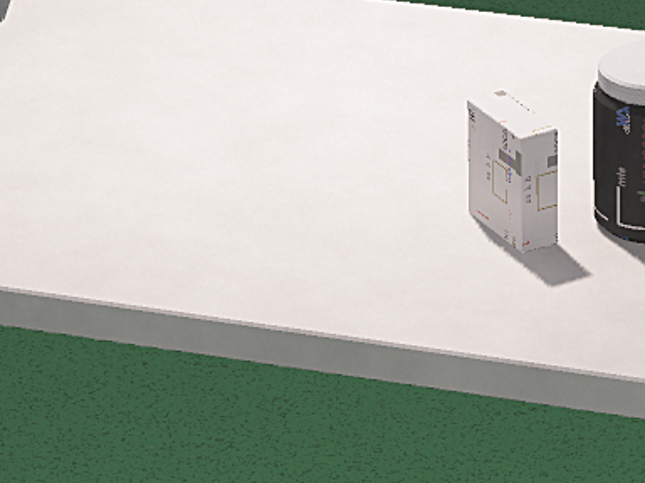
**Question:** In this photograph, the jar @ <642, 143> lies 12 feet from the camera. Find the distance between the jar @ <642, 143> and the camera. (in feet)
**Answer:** 12 feet

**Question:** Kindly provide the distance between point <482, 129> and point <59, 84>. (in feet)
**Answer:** 1.5 feet

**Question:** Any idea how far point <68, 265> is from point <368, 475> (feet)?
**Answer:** 4.2 feet

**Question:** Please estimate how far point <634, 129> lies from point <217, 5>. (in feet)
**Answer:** 2 feet

